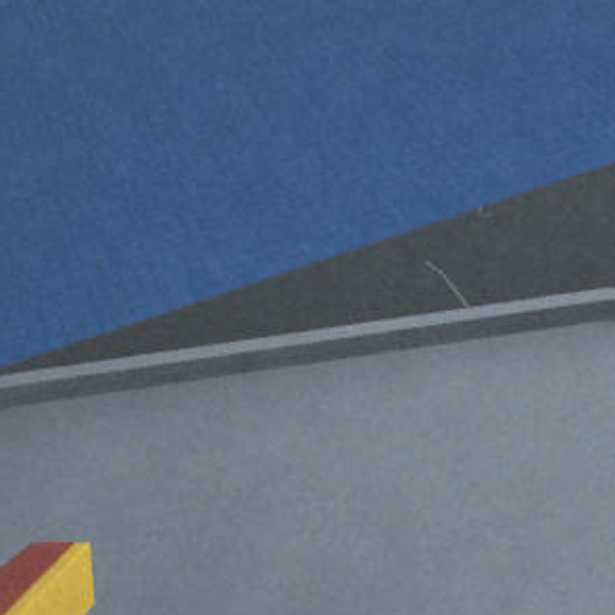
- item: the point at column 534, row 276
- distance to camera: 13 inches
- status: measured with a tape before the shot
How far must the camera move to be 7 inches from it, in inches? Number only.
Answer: 6
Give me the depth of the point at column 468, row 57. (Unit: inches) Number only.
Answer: 96.9
